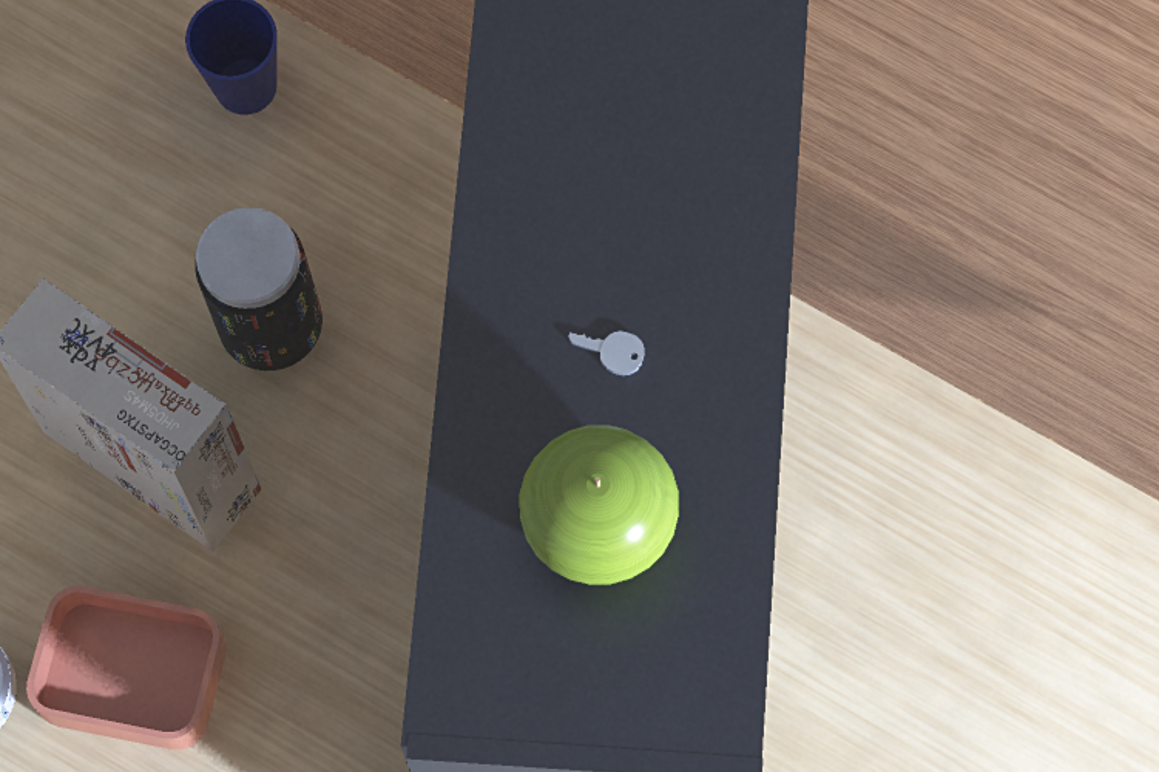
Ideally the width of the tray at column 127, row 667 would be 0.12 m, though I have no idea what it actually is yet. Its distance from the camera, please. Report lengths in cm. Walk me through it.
Real size ≈ 13.3 cm
Edge pixels: (35, 649), (217, 685)
Apparent size = √((217 − 35)² + (685 − 649)²) = 186 px
Focal length ≈ 3280 px
Depth = focal length × real size / apparent size = 3280 × 13.3 / 186 = 234.5 cm
